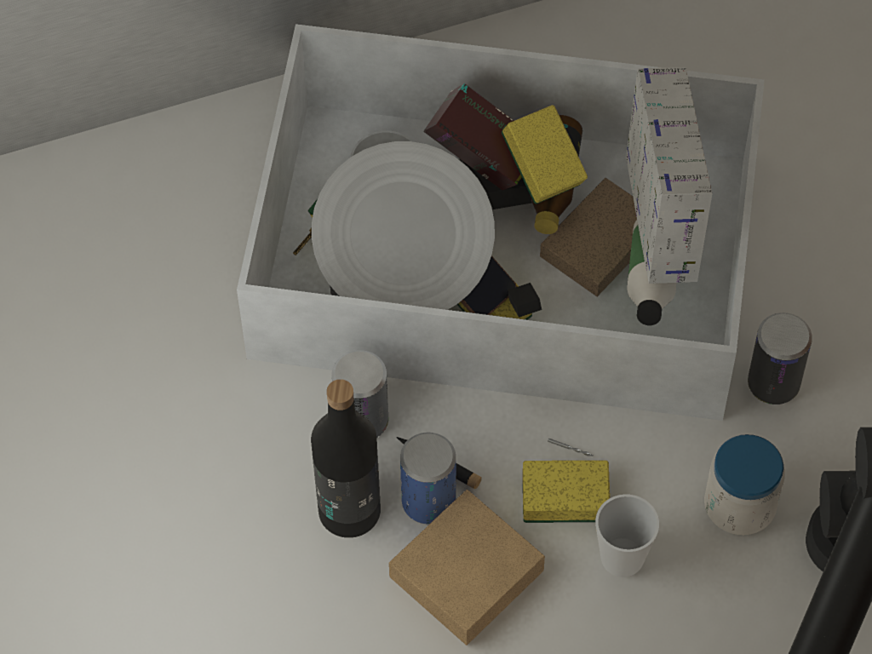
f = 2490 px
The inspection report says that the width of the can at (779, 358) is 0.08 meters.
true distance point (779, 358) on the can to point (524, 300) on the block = 0.41 meters
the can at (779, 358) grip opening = 0.08 meters
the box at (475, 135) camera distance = 3.89 meters
